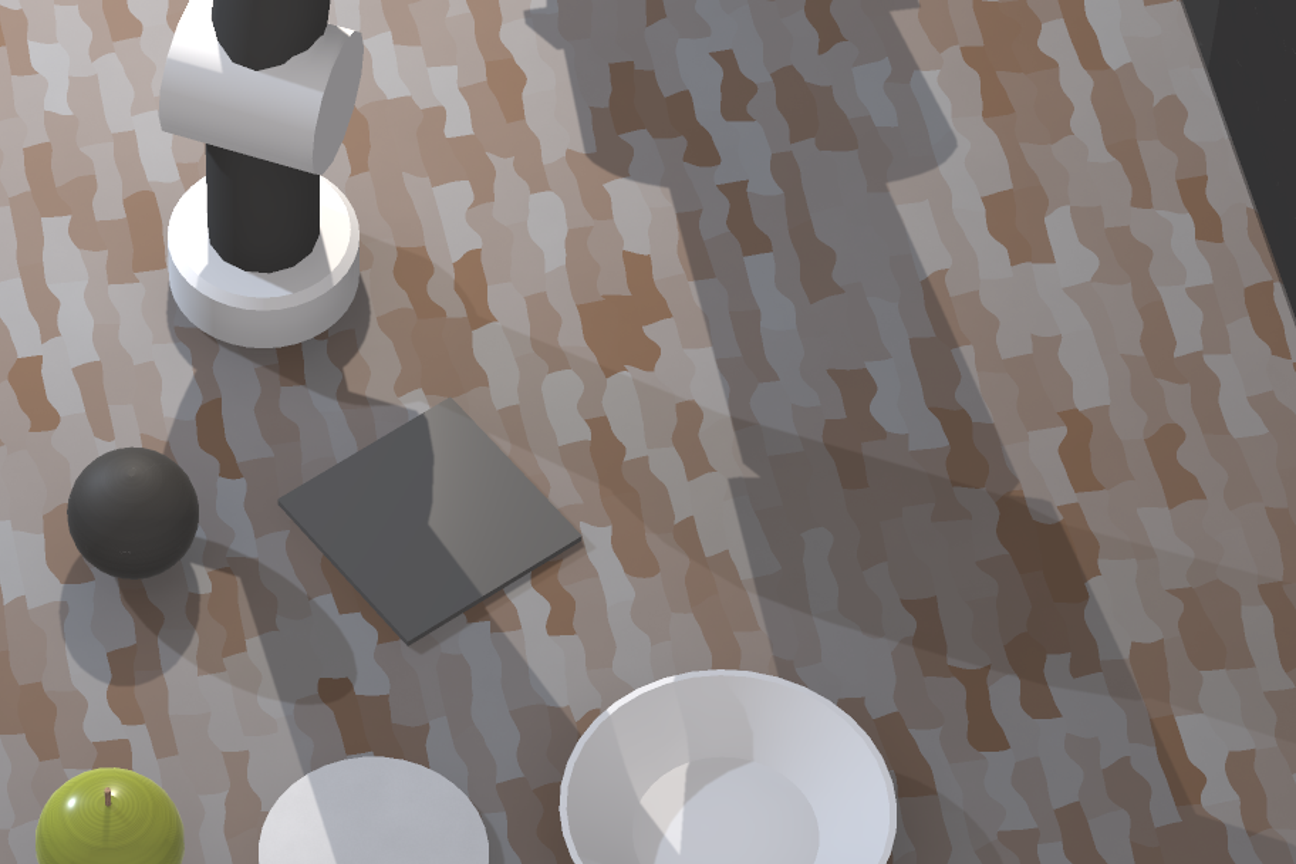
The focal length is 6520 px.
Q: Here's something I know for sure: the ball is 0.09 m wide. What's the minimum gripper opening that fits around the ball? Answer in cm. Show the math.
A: Actual span = 9.0 cm (given)
No estimate is needed, so the answer is 9.0 cm.
